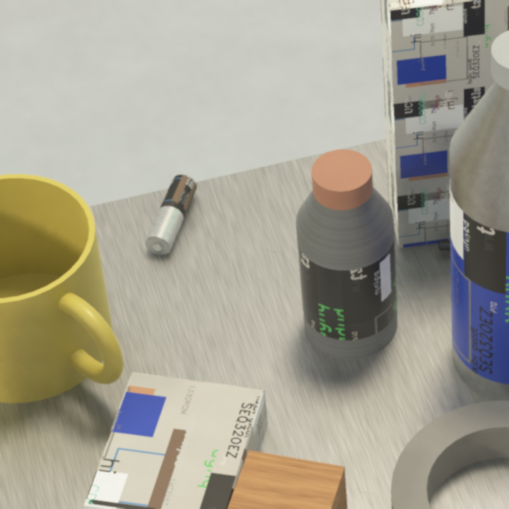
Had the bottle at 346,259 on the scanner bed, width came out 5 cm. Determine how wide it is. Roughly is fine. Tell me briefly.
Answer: The width across the bottle at 346,259 works out to 5 cm.
